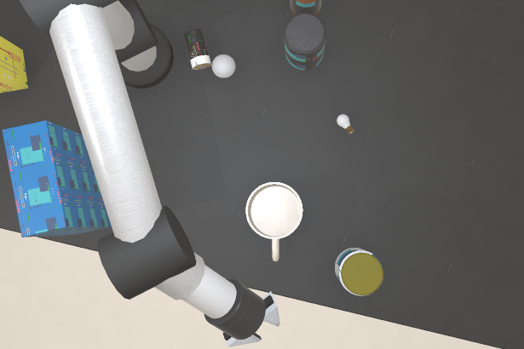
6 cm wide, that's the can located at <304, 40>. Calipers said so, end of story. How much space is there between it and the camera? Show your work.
Real size = 6.0 cm (from the question)
Endpoints: (285, 40), (325, 40)
Apparent size = 325 - 285 = 40 px
Focal length: about 690 px
Depth = focal length * real size / apparent size = 690 * 6.0 / 40 = 103.5 cm
